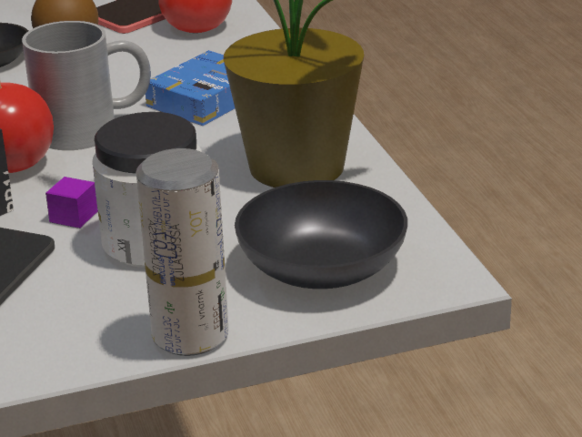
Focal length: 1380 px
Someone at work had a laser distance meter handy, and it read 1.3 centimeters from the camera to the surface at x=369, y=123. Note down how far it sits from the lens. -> About 281.5 centimeters, going by the photo. Is 1.3 centimeters a typo?
